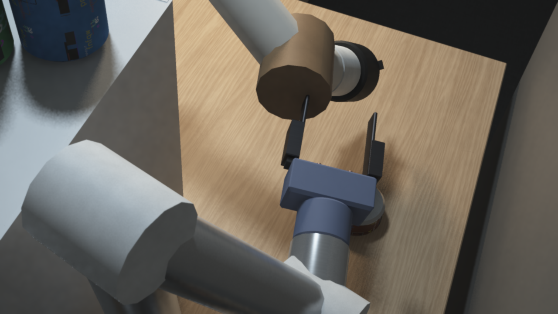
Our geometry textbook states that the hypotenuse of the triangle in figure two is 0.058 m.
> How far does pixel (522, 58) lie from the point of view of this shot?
About 2.704 m
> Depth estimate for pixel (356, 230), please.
About 0.933 m
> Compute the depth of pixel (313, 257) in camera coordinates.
About 0.623 m
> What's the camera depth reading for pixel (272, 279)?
About 0.532 m
